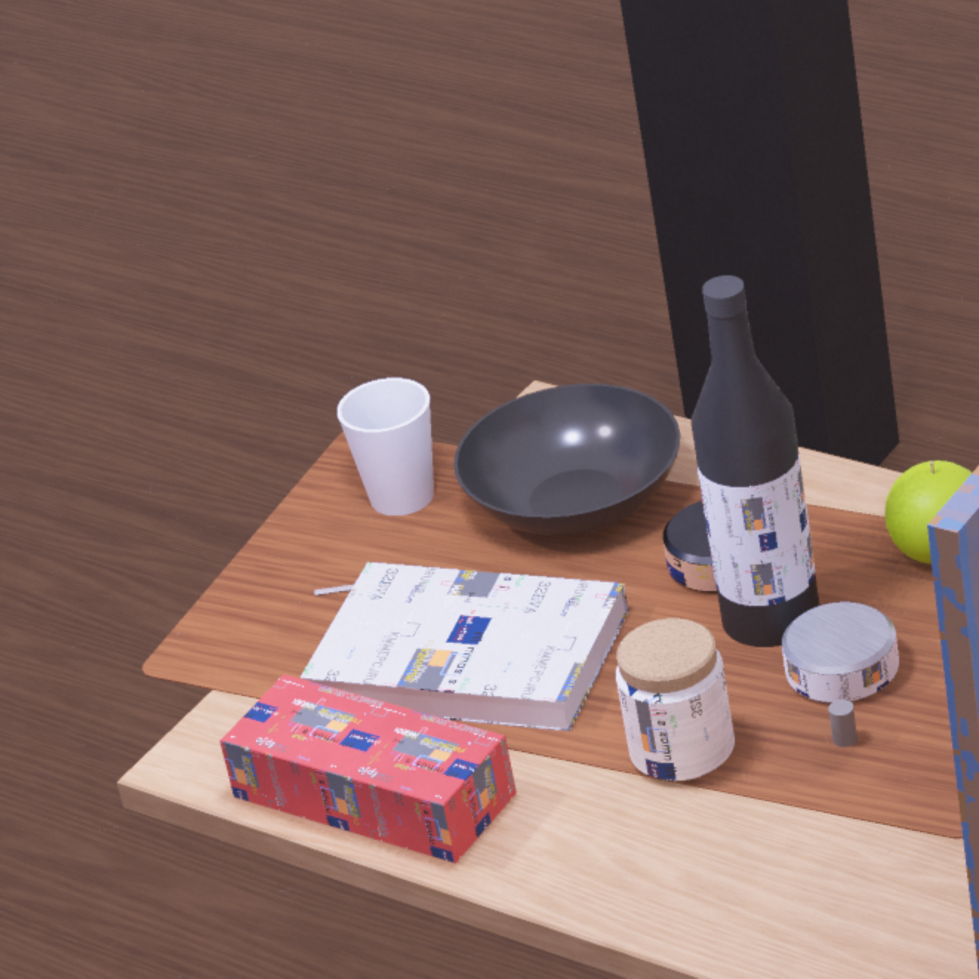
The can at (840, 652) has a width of 0.08 meters.
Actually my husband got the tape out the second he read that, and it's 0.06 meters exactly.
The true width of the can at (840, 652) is 0.06 meters.
